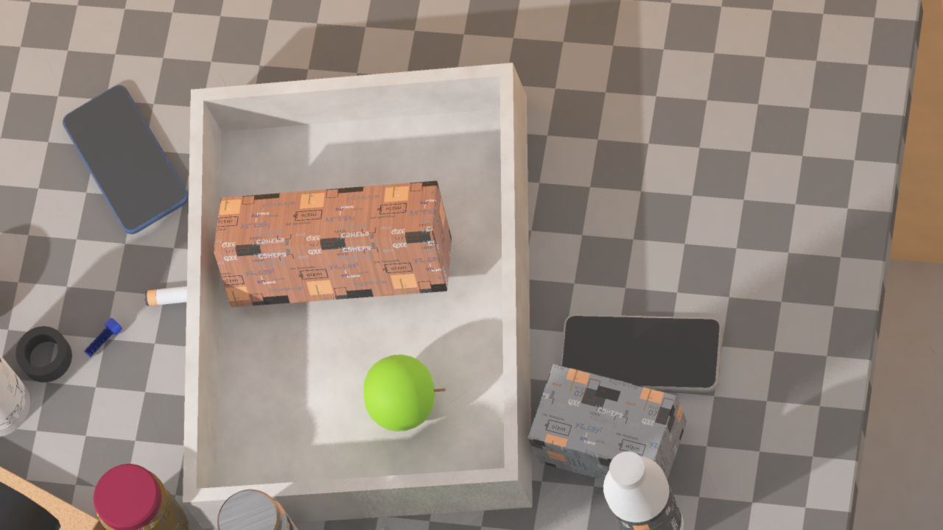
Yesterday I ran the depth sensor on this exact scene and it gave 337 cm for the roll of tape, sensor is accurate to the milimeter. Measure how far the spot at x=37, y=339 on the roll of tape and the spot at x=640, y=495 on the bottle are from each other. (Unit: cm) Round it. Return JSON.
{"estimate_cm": 56}

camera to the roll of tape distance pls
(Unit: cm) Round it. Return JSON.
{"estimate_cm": 337}

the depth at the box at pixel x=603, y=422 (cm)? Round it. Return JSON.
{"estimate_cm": 320}

